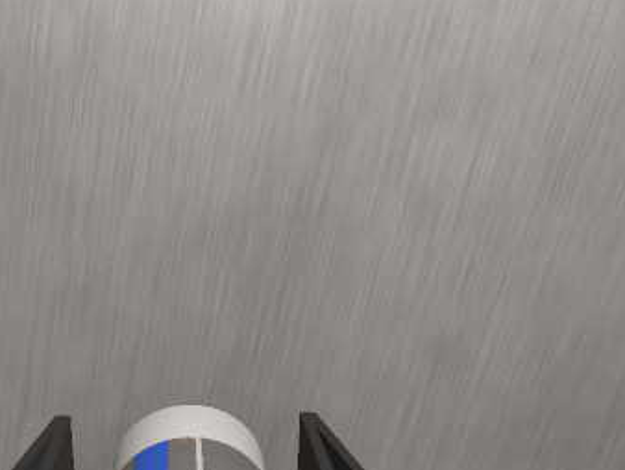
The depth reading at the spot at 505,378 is 21.1 centimetres.
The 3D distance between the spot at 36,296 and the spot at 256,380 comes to 6.9 centimetres.
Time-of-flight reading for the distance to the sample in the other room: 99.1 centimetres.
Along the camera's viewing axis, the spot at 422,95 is 17.5 centimetres out.
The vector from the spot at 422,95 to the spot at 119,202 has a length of 8.5 centimetres.
